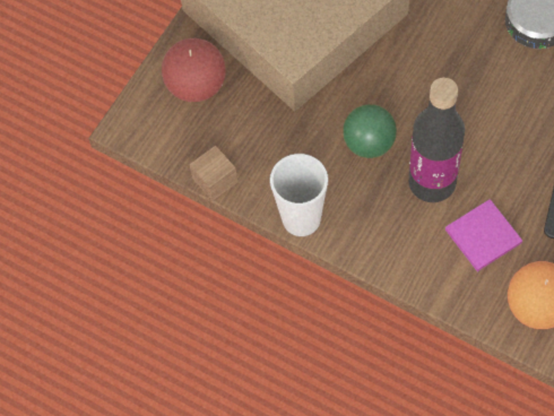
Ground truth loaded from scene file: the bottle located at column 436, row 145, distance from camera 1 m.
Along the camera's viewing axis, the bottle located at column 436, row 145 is 1 m out.
